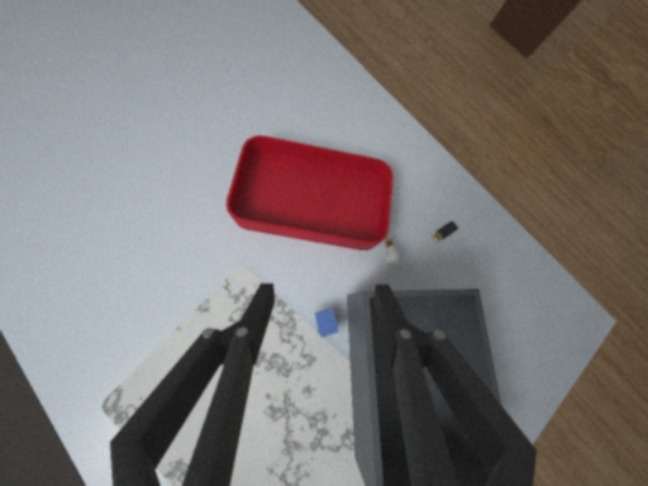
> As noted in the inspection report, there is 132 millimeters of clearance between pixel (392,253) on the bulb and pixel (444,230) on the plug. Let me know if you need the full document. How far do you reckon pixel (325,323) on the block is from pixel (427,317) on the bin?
~193 millimeters.
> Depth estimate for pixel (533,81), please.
~2110 millimeters.
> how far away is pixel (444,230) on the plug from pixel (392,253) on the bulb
132 millimeters.
